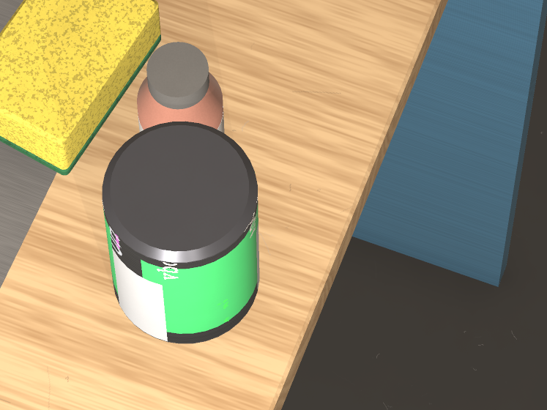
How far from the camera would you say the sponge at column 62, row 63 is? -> About 5.2 ft.
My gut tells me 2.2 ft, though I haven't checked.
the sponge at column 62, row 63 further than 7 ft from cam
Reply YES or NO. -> NO.
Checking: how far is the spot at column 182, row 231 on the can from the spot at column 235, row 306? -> About 0.3 ft.
